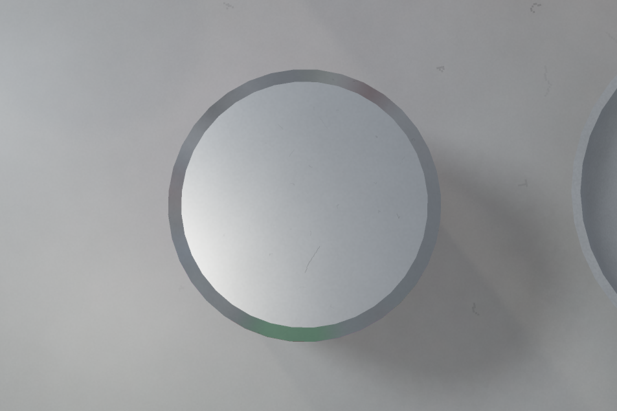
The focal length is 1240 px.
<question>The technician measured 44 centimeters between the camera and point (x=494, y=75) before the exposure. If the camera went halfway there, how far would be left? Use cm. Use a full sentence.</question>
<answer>It works out to 22 centimeters.</answer>
